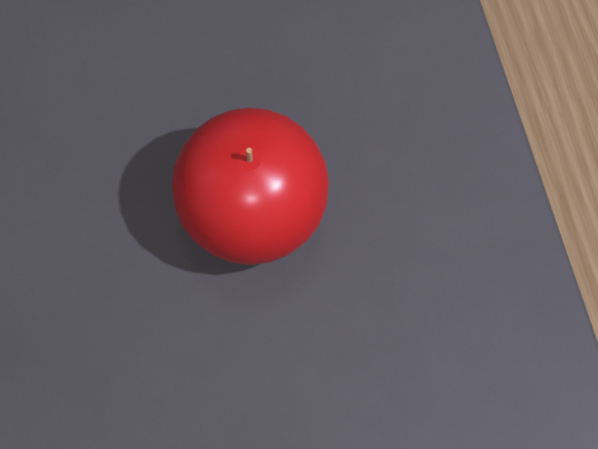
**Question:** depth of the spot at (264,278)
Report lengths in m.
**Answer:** Approximately 0.722 m.

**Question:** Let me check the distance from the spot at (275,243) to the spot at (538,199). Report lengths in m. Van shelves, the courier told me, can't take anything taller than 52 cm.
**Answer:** Approximately 0.135 m.

